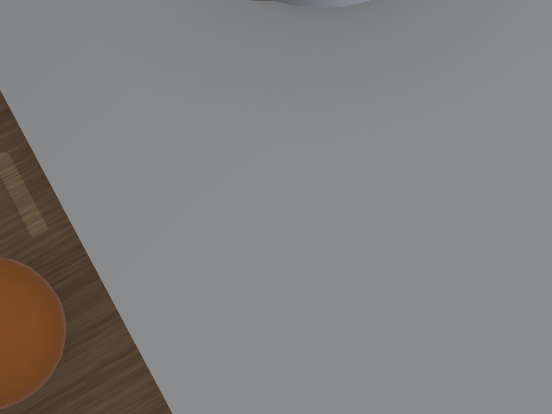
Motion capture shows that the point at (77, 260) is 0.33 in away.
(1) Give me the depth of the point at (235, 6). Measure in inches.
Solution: Maybe 10.6 in.
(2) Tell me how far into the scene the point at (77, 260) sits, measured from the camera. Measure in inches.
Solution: I think there's been a mix-up: it looks like 22.3 in, not 0.33 in.
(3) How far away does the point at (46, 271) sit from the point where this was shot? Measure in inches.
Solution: The depth is 22.2 in.
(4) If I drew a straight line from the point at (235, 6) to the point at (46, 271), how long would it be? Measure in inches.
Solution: Straight line: 13.1 in.
